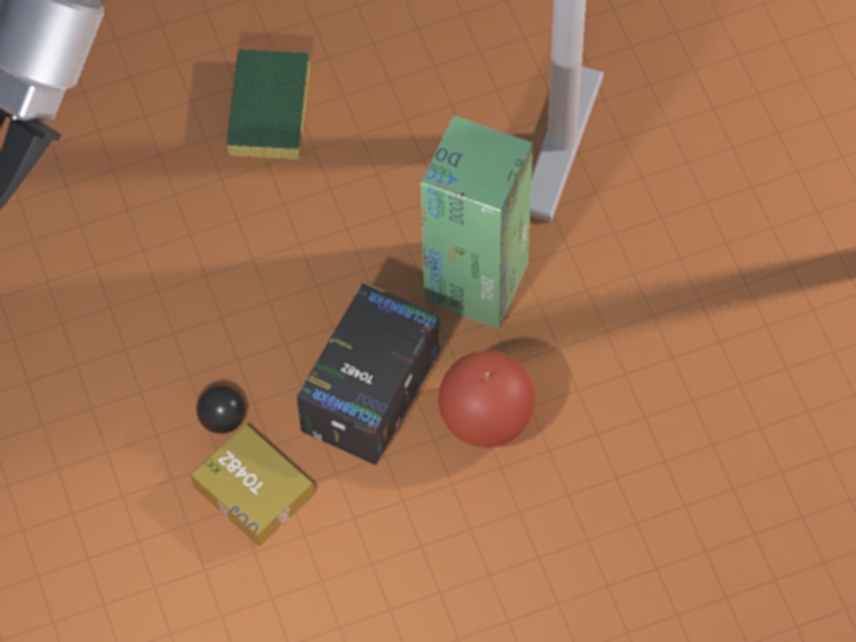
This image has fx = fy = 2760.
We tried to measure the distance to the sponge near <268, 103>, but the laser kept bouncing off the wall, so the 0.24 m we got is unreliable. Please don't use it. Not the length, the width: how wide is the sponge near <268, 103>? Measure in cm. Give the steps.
Depth ≈ 249.6 cm
Edges: (232, 100), (305, 108)
Apparent span = √((305 − 232)² + (108 − 100)²) = 73 px
True span = depth × apparent span / focal length = 249.6 × 73 / 2760 = 6.6 cm
